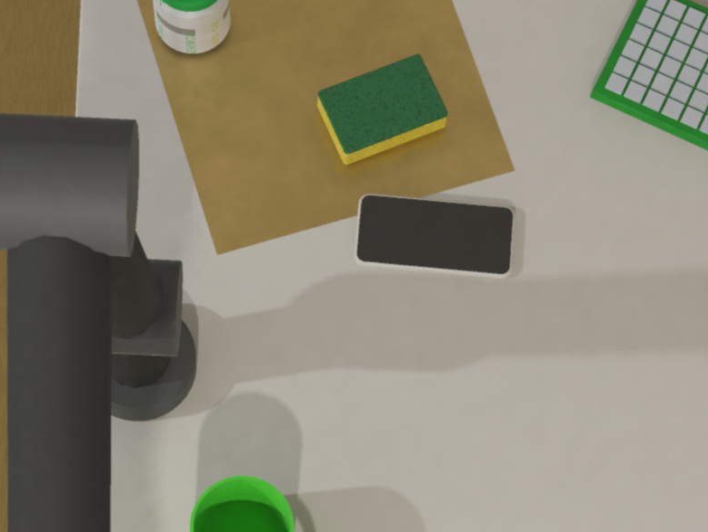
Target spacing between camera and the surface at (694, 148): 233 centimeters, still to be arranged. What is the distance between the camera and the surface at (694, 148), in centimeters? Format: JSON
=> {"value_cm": 197}
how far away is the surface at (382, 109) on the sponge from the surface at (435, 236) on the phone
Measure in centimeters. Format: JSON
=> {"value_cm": 13}
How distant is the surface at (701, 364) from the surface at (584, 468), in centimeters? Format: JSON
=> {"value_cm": 14}
